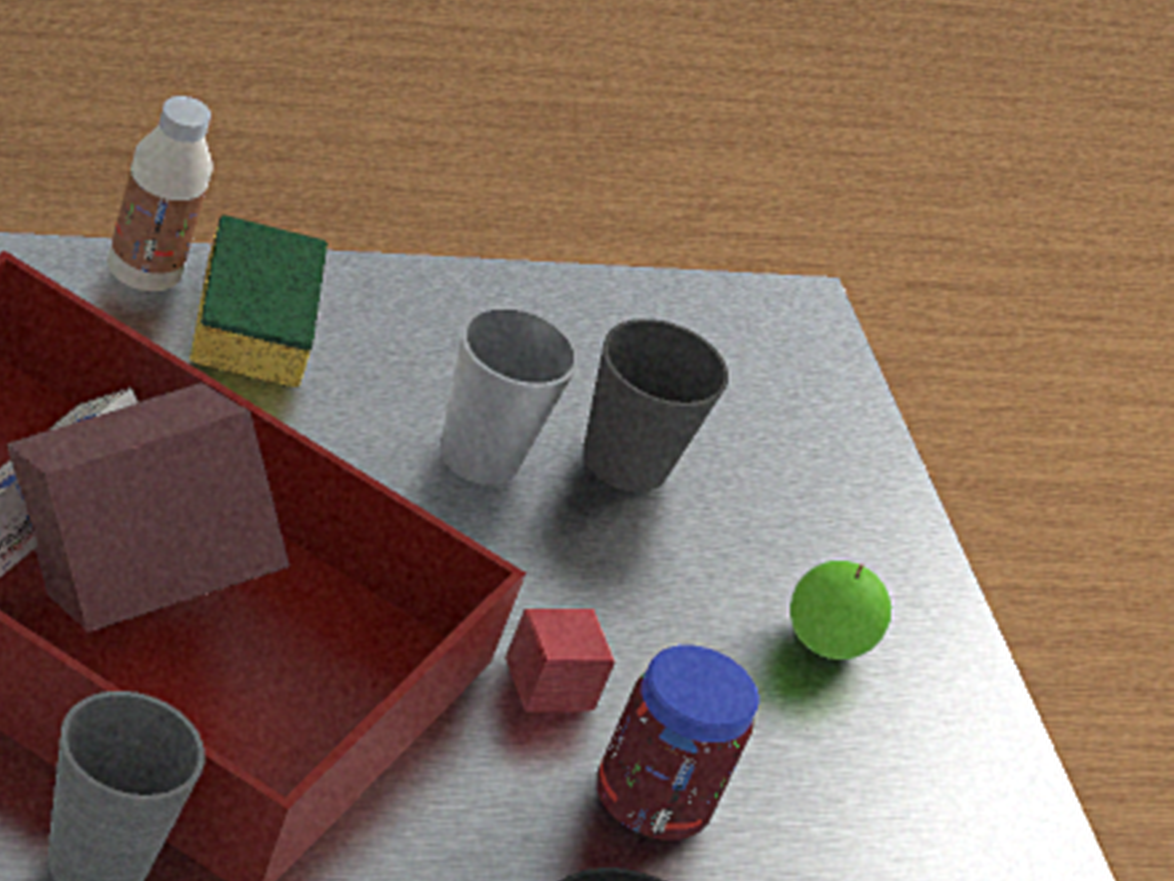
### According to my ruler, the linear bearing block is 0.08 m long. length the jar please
0.11 m

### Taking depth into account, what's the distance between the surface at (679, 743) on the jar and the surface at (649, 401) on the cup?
0.29 m

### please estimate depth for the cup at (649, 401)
2.28 m

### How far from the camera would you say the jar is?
2.08 m

